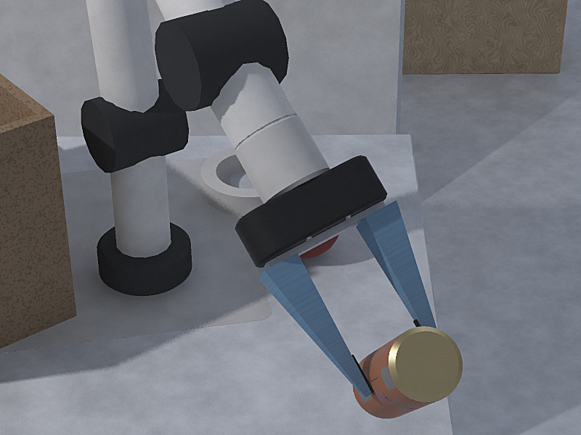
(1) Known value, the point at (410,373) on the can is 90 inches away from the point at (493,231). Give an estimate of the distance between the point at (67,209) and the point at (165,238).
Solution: Straight line: 7.3 inches.
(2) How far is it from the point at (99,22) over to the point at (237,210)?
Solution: Straight line: 12.8 inches.
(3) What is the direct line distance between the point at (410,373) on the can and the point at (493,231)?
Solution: I get 90 inches.
